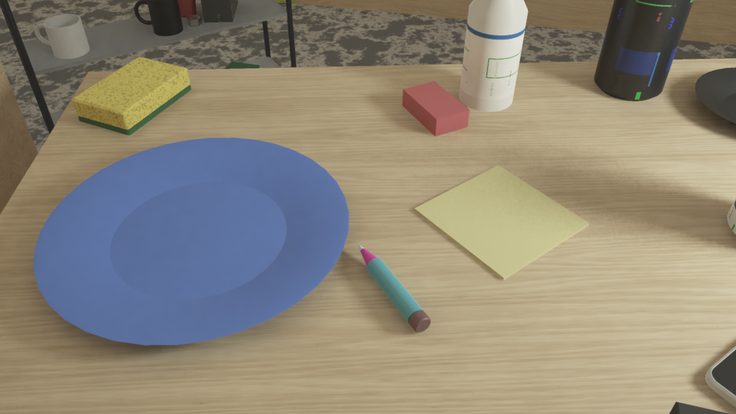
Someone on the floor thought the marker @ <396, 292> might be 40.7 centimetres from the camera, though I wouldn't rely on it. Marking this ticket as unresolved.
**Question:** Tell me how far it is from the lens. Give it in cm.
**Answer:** Along the camera's viewing axis, the marker @ <396, 292> is 47 centimetres out.

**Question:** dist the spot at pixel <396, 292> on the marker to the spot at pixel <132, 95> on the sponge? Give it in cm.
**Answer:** From the spot at pixel <396, 292> on the marker to the spot at pixel <132, 95> on the sponge it is 37.9 centimetres.

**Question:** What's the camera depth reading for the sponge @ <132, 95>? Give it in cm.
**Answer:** The camera sees the sponge @ <132, 95> at a depth of 66.4 centimetres.

